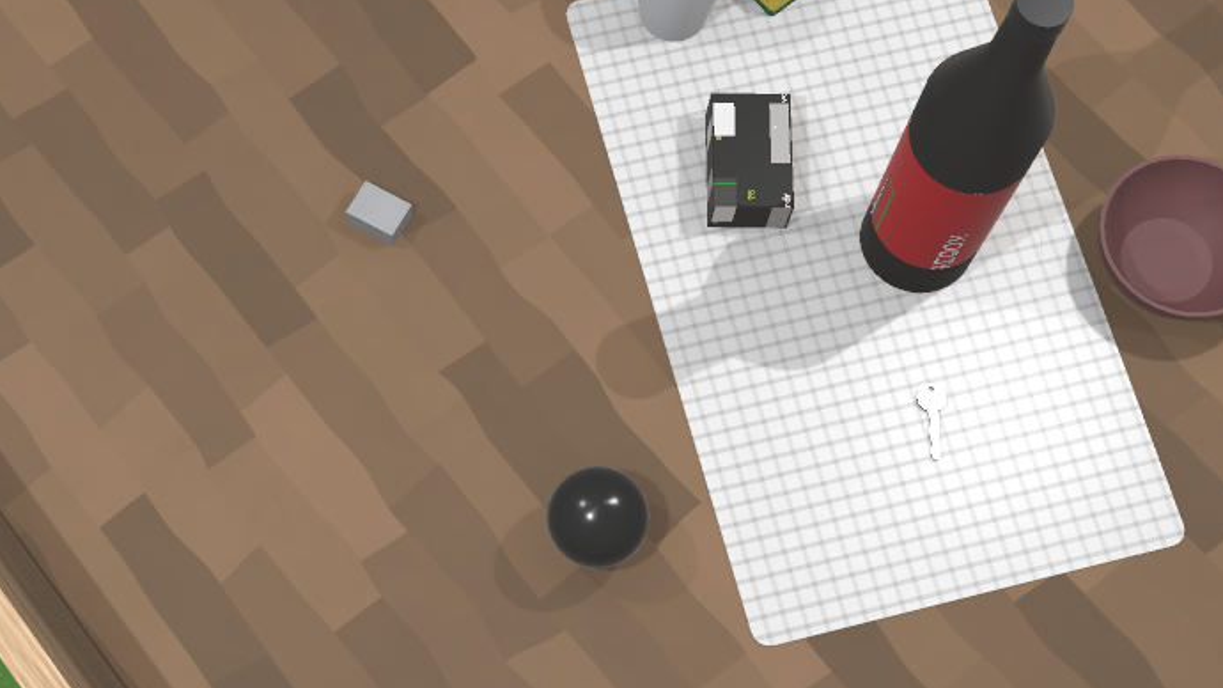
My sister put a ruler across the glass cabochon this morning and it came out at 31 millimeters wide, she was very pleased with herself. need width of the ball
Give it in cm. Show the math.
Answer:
Distance from the camera ≈ 118.4 cm
Opposite edges: (546, 517), (647, 517)
Apparent size = 647 − 546 = 101 px
Focal length ≈ 1950 px
True size = distance from the camera × apparent size ÷ focal length = 118.4 × 101 ÷ 1950 = 6.1 cm
